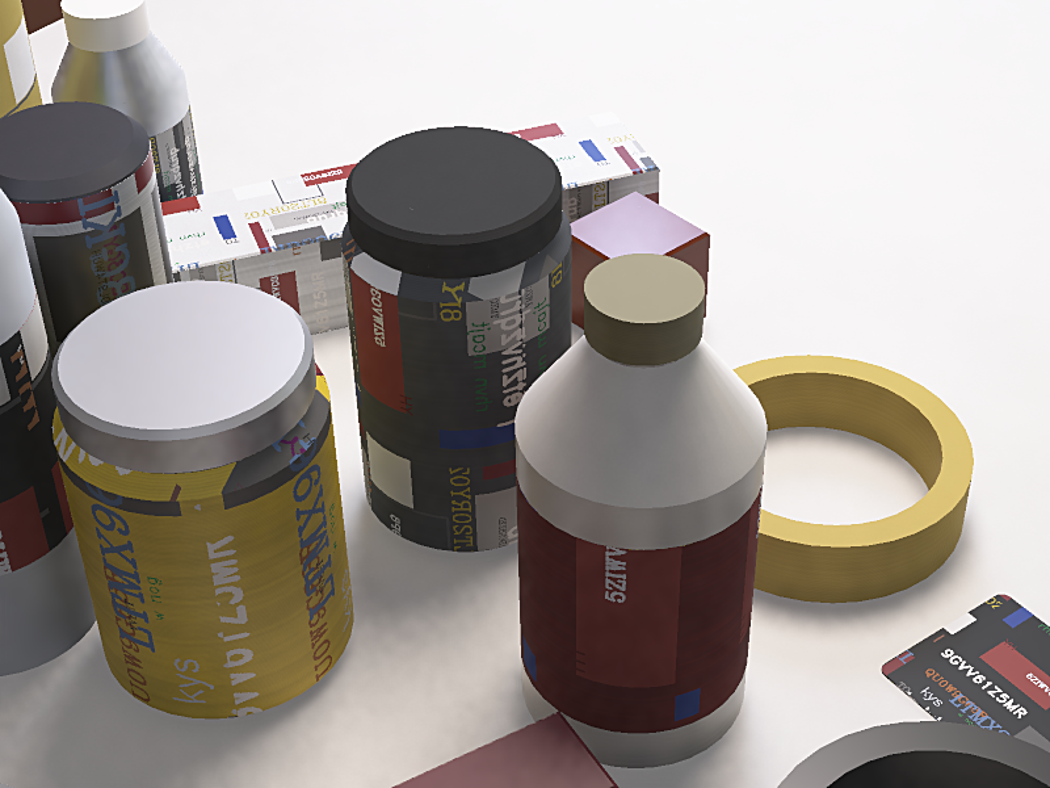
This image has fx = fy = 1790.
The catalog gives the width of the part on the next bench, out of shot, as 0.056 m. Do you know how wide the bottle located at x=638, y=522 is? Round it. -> 0.06 m
